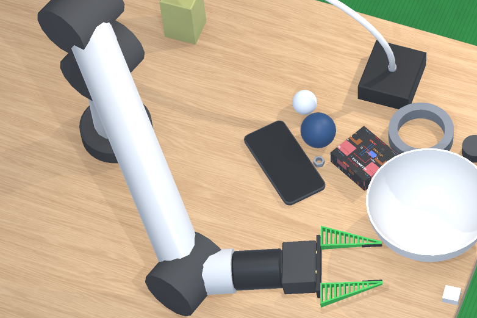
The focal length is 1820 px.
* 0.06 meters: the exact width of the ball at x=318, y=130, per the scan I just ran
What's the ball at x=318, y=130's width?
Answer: 0.06 meters
